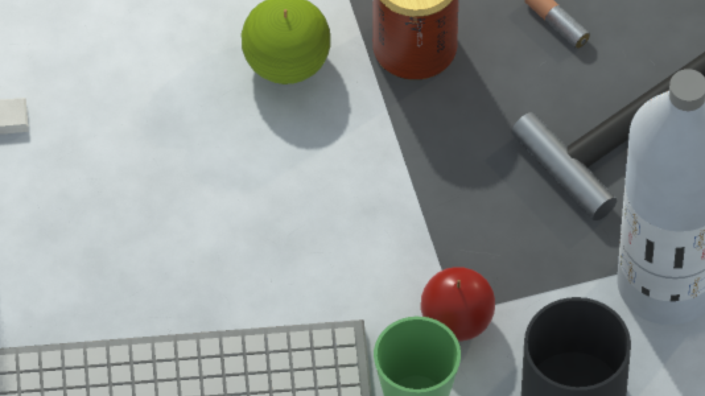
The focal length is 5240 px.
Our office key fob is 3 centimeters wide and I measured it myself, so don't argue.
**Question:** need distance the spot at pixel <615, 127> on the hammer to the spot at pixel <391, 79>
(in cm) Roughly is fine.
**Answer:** 20

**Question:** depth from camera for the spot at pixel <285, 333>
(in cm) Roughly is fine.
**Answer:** 441

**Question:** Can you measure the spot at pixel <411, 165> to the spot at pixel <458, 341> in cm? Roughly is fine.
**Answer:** 19

